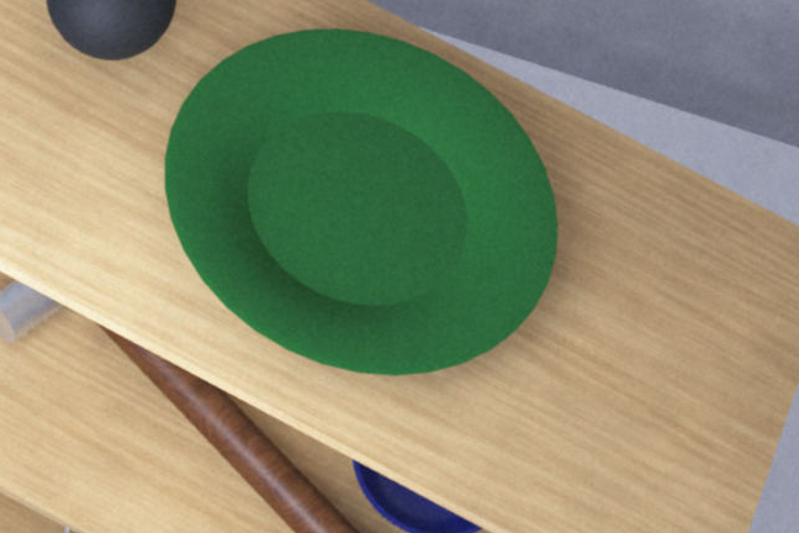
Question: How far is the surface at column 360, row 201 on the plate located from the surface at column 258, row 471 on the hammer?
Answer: Roughly 20.2 cm in a straight line.

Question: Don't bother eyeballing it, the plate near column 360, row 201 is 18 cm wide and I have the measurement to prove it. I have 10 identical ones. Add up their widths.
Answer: It works out to 180 cm.

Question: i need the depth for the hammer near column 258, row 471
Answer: 91.2 cm from the camera.

